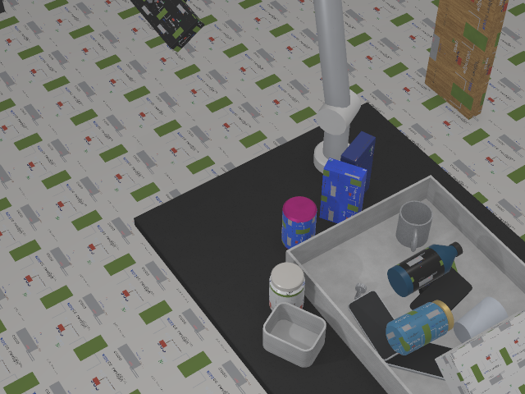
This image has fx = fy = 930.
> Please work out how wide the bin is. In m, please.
0.13 m
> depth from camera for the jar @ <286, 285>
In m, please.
1.88 m
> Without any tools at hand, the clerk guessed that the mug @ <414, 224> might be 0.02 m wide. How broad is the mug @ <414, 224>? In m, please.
0.07 m
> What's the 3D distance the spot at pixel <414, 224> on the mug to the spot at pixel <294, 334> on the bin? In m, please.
0.36 m
